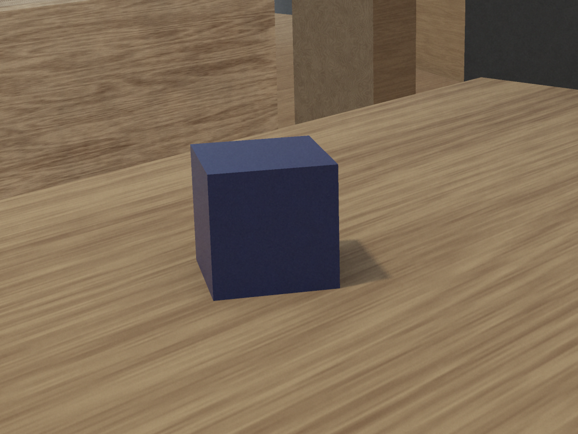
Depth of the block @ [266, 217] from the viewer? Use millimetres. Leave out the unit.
337
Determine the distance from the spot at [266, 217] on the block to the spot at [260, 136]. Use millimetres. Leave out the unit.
207
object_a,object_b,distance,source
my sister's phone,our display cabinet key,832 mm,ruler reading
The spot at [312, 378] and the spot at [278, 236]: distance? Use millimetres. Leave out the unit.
62
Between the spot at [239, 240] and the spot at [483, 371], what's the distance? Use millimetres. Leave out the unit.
85
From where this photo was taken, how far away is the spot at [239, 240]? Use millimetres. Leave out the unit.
338
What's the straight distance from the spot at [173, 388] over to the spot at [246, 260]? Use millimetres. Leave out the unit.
64
